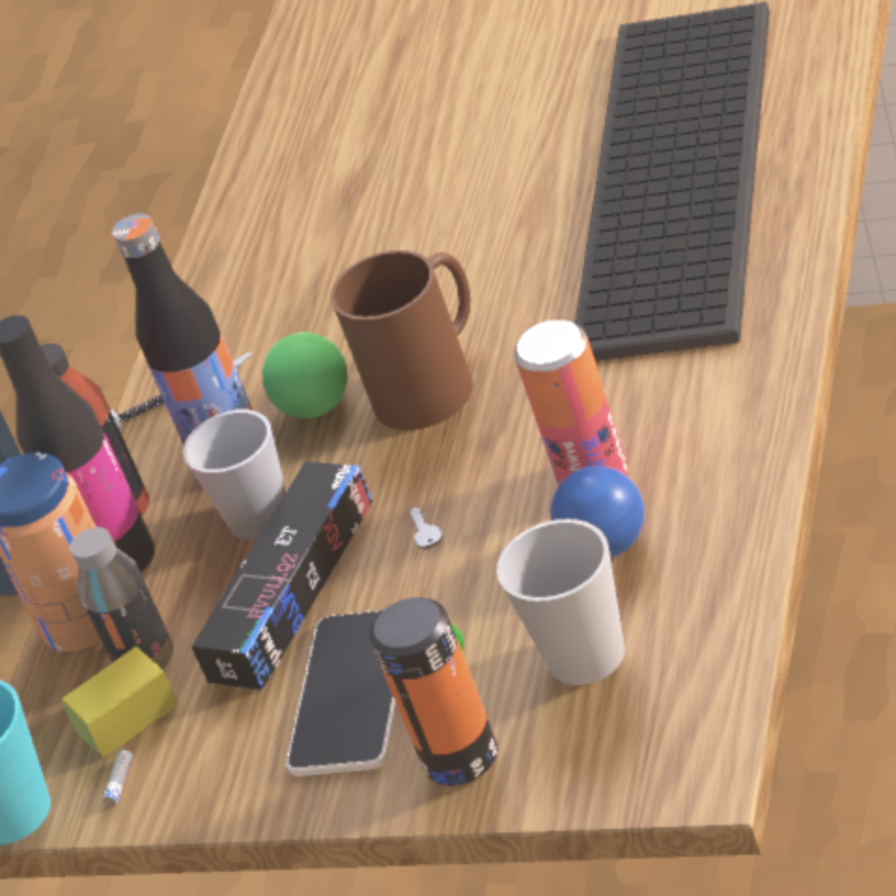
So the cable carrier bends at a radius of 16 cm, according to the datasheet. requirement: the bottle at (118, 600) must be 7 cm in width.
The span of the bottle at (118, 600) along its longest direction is 10 cm.
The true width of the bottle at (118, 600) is 4 cm.
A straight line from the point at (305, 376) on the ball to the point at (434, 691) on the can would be 43 cm long.
